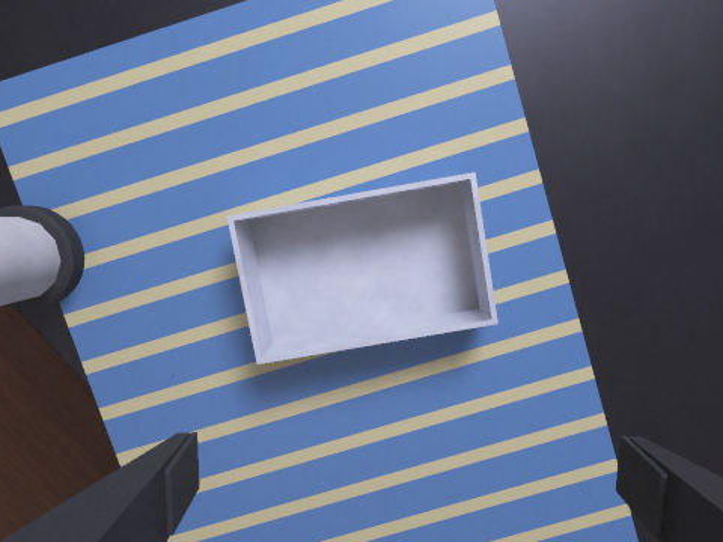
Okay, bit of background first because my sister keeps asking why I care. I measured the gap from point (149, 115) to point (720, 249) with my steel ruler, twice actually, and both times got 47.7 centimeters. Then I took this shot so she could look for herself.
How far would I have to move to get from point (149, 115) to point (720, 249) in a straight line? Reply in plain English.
Taking depth into account, point (149, 115) and point (720, 249) are 47.7 centimeters apart.
